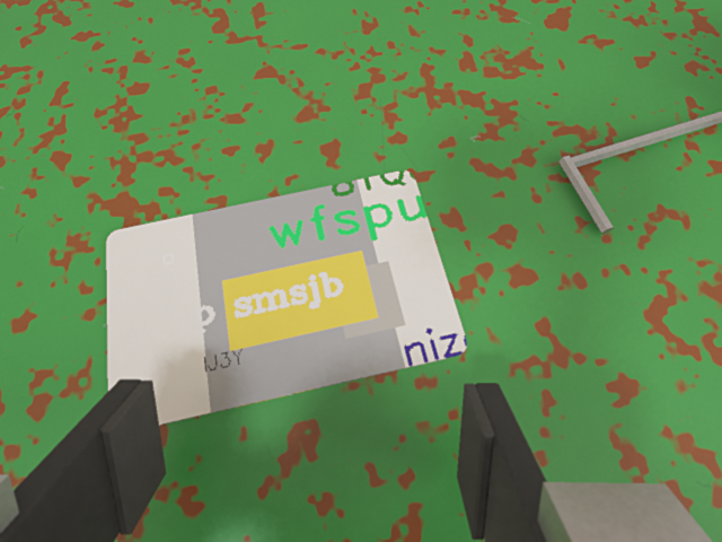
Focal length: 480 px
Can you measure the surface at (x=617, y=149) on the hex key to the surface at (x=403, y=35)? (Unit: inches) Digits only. 3
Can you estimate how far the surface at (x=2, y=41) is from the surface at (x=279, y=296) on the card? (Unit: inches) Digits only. 5.4
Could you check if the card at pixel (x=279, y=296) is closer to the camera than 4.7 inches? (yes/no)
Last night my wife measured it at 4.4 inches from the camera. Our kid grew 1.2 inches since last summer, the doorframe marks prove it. Yes
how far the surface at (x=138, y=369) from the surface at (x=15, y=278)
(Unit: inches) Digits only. 1.7
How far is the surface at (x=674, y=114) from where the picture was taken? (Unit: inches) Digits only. 5.1
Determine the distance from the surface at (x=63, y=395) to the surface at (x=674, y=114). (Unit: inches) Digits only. 6.6
